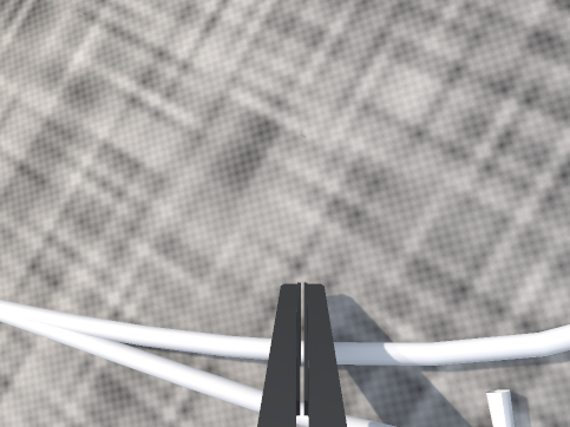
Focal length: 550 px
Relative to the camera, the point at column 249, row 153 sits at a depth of 13.9 centimetres.
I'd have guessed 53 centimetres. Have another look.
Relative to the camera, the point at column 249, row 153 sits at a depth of 13.9 centimetres.
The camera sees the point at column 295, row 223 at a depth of 13.1 centimetres.
